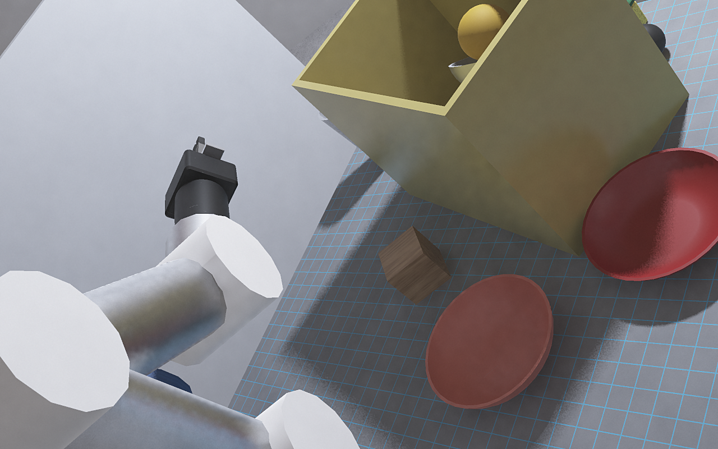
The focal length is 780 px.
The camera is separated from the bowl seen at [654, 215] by 28.2 inches.
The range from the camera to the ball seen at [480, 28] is 30.3 inches.
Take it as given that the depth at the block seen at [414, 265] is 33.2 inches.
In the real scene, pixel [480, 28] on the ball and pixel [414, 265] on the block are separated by 10.1 inches, point to point.
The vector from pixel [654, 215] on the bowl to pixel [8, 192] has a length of 31.4 inches.
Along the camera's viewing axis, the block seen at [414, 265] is 33.2 inches out.
